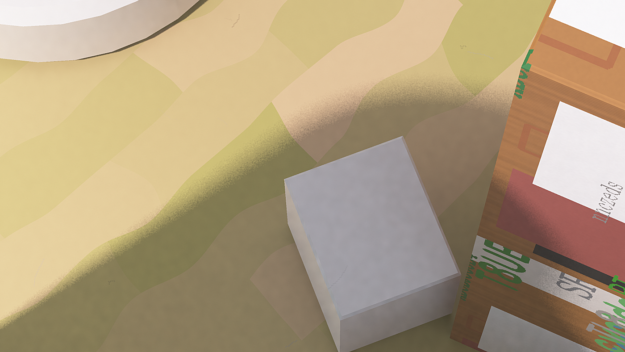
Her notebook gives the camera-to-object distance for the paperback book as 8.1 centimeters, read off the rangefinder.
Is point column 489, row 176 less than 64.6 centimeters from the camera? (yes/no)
Yes
